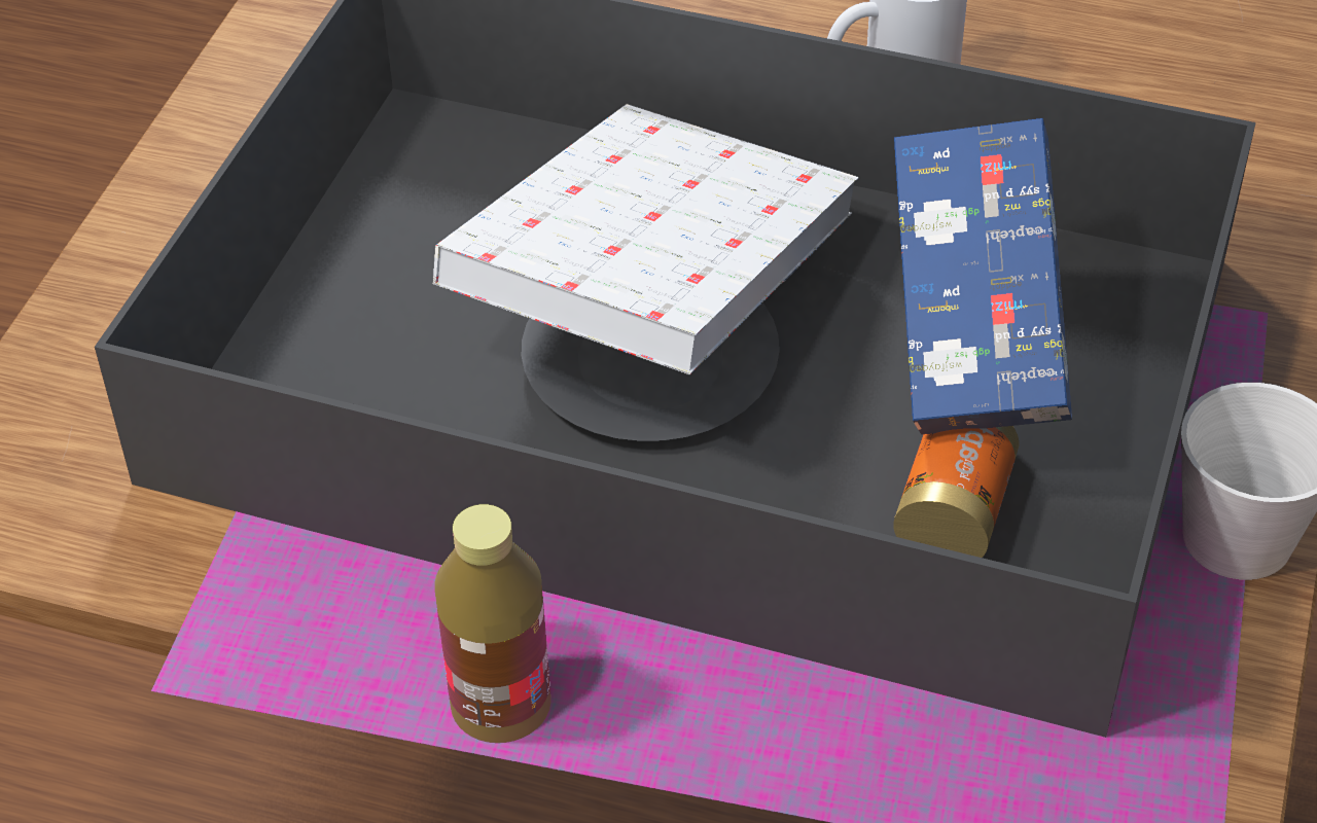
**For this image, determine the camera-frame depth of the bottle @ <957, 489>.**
1.33 m.

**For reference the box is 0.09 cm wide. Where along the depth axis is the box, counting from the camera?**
1.35 m.

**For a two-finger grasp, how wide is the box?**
0.09 cm can't be right. It looks like about 0.09 m.

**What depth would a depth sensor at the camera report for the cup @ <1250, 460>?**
1.38 m.

